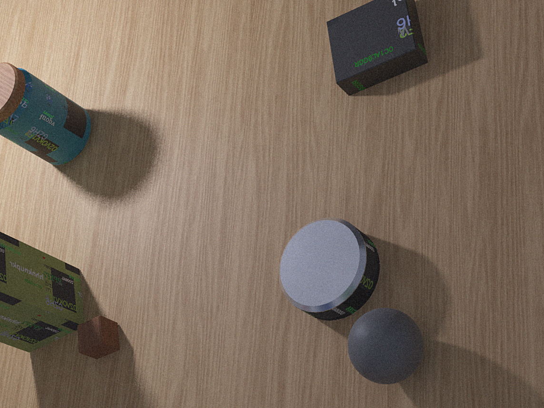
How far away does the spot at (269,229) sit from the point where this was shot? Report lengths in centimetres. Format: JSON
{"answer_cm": 95}

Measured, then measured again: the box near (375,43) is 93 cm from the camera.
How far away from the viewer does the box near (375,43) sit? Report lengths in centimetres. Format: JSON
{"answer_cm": 93}

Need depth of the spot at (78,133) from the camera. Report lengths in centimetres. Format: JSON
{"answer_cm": 111}

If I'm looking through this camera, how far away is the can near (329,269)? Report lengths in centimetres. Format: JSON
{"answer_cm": 85.7}

